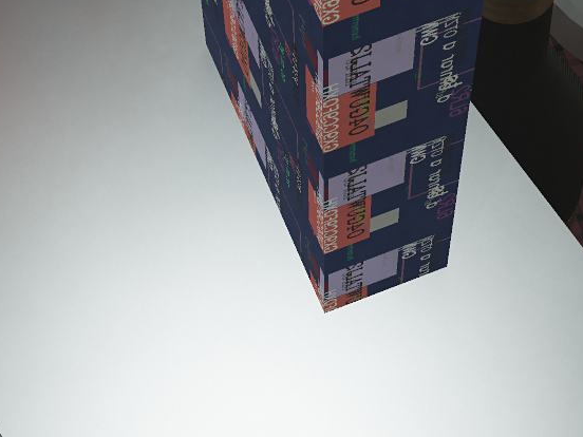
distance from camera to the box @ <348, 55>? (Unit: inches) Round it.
about 17 in
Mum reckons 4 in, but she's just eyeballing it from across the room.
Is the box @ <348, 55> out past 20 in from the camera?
nope
